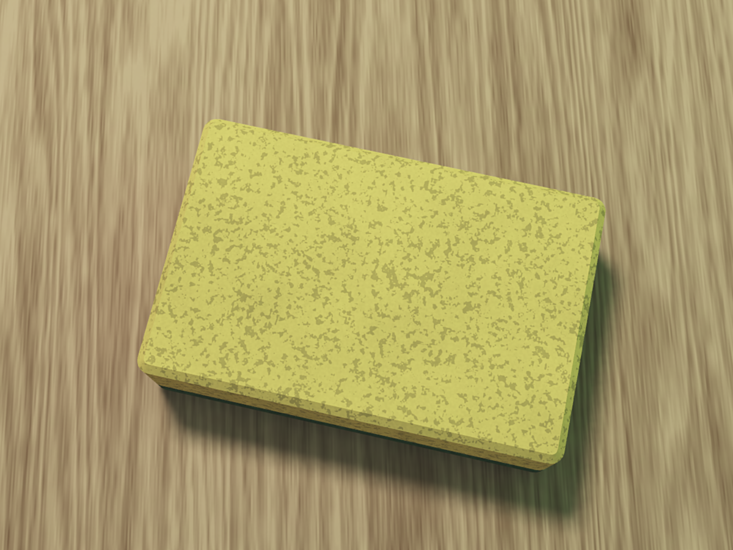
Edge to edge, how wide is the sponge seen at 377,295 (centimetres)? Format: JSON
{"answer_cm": 7.2}
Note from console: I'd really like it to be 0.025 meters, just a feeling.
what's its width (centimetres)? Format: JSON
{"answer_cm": 7.2}
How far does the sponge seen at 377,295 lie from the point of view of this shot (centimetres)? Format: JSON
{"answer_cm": 26.2}
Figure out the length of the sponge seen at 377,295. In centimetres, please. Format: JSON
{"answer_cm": 10.7}
